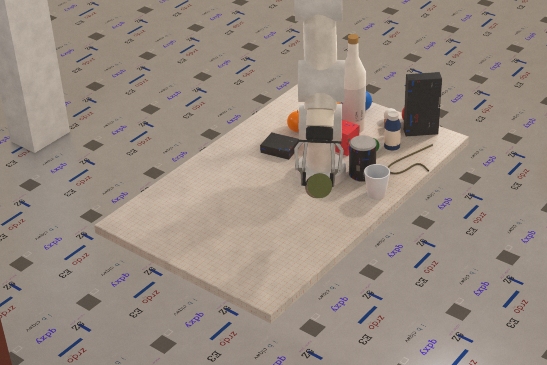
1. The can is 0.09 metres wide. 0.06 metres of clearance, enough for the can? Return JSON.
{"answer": false}
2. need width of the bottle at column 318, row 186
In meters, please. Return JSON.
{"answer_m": 0.08}
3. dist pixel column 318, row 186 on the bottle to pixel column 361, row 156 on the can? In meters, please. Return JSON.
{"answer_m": 0.46}
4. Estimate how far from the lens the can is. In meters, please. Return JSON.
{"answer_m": 3.58}
